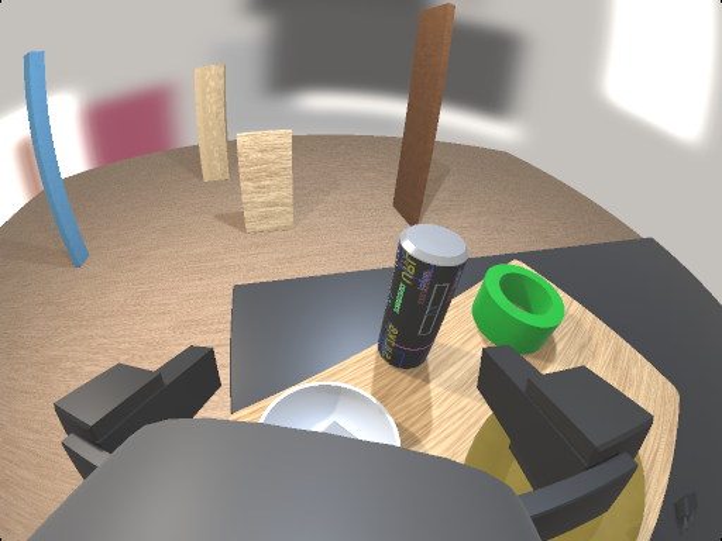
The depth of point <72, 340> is 76 cm.
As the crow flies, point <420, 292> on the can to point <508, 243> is 185 cm.
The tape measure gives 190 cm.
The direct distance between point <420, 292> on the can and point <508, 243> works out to 190 cm.
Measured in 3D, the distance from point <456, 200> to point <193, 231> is 207 cm.
